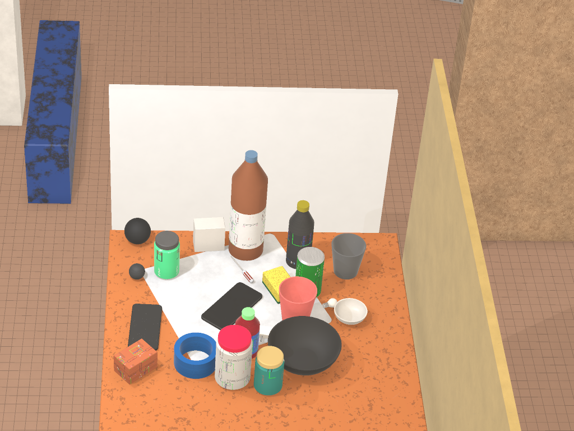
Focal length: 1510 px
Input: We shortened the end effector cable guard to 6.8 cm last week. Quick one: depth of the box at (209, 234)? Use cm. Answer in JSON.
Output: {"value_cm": 376}
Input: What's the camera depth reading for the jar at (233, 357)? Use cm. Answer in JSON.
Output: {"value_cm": 338}
